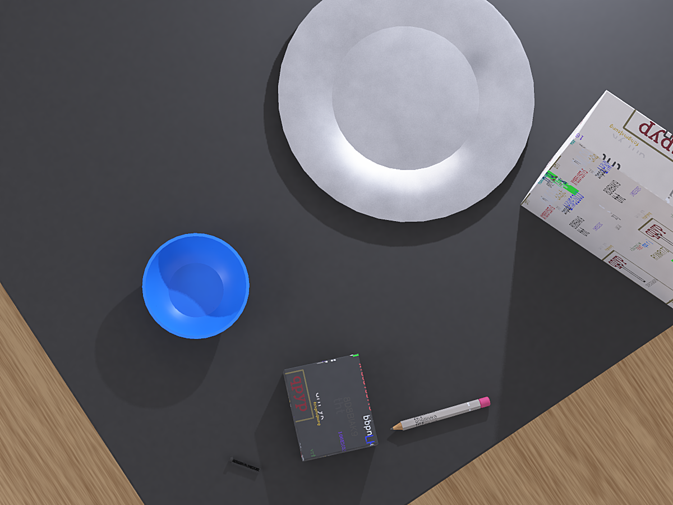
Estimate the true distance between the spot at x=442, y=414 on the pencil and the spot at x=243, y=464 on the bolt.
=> 0.21 m.
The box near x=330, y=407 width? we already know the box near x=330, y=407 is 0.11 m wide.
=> 0.11 m.
